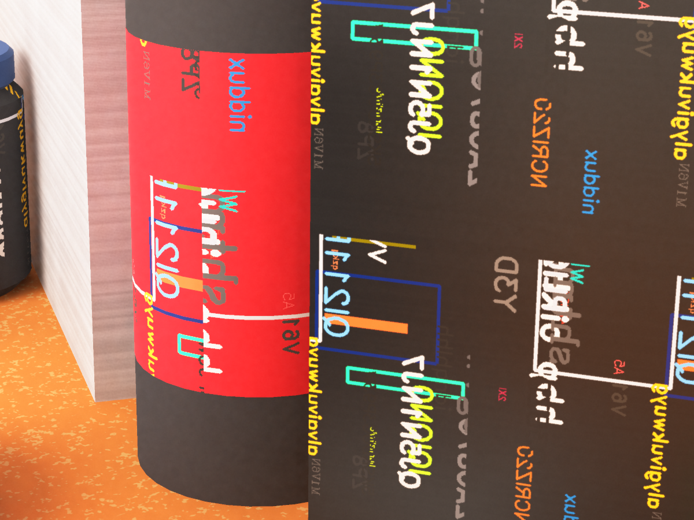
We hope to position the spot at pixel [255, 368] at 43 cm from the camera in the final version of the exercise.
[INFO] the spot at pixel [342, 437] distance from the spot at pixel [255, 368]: 12 cm
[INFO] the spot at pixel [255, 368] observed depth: 57 cm
